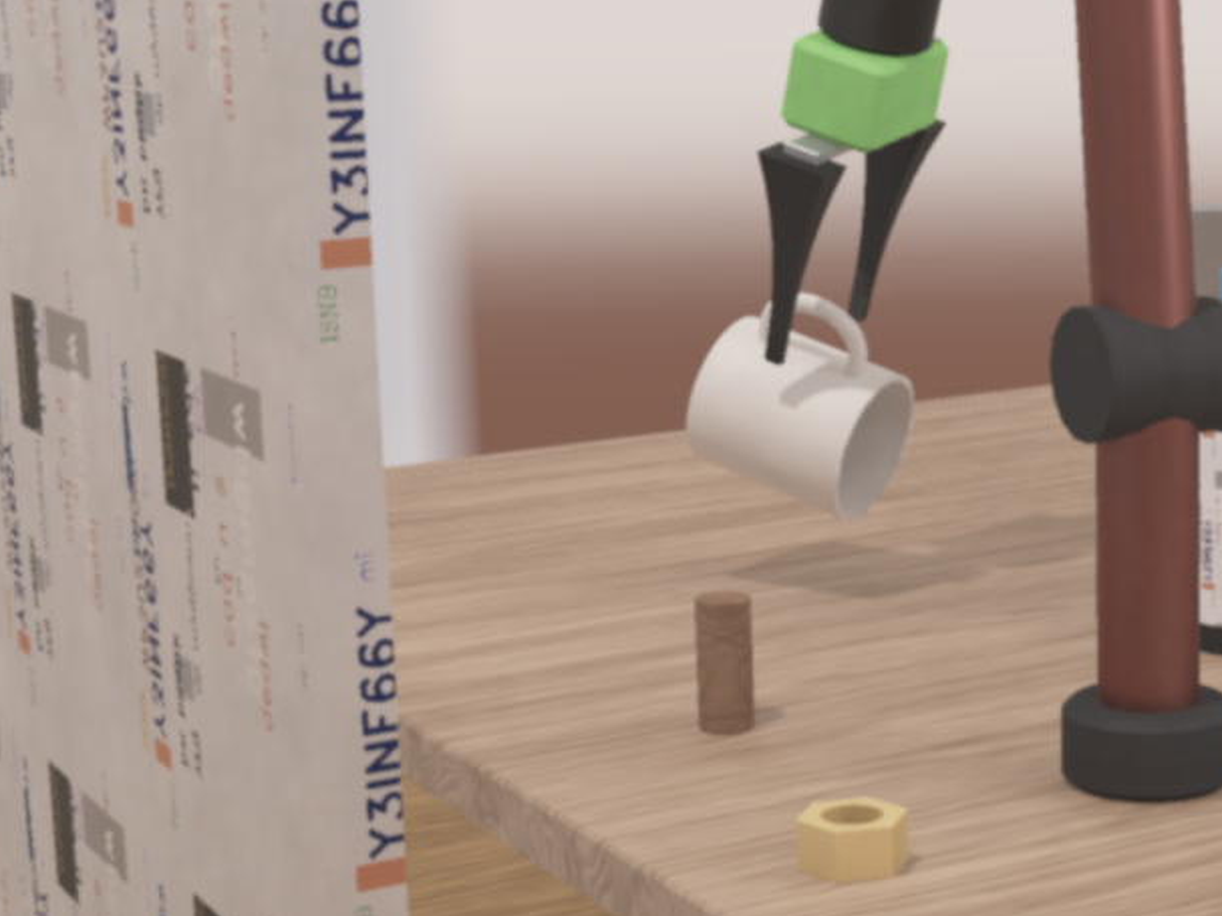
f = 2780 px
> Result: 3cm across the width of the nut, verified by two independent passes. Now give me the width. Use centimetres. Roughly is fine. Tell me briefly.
3cm
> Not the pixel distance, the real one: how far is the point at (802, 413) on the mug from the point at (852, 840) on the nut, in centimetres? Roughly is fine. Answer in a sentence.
It comes to 31cm.
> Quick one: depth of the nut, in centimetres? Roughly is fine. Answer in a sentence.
It's 76cm away.
